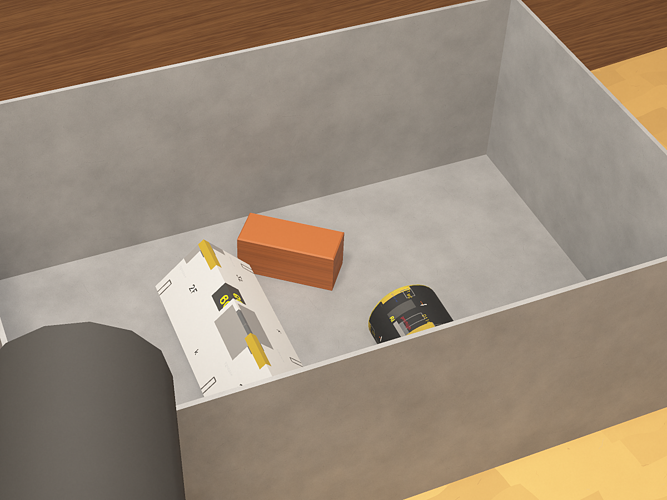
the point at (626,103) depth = 58 inches.
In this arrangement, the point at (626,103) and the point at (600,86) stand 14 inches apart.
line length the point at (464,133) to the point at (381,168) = 4 inches.
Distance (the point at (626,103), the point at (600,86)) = 14 inches.
